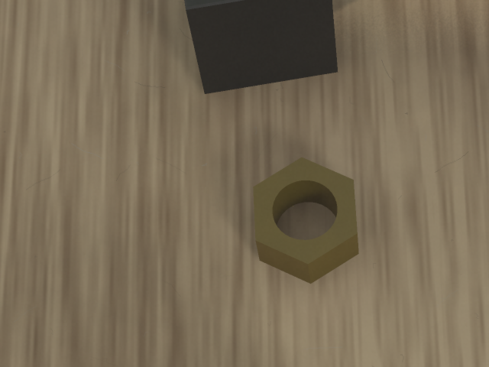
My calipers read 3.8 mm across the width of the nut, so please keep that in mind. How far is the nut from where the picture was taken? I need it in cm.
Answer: about 70.8 centimeters
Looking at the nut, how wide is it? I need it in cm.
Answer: 3.8 mm can't be right. It looks like about 3.8 centimeters.
